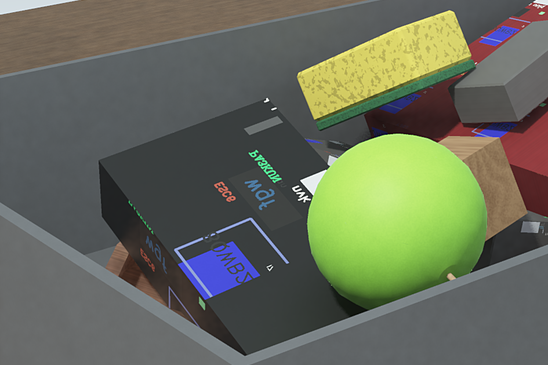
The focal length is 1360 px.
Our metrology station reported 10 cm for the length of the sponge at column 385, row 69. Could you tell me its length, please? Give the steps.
Physical span = 10.0 cm (given)
So the length is 10.0 cm.
